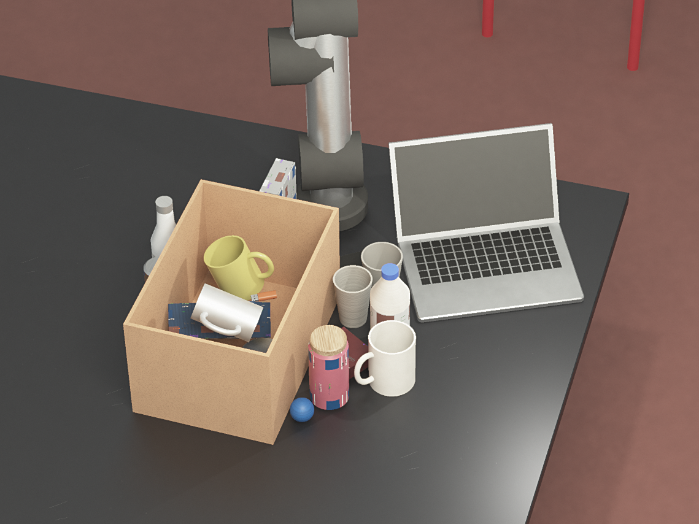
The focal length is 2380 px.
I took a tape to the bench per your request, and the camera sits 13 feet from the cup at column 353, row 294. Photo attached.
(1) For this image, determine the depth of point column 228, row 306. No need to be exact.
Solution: Approximately 13 feet.
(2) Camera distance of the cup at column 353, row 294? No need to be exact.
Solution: 13 feet.
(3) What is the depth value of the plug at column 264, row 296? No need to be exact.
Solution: Approximately 13 feet.
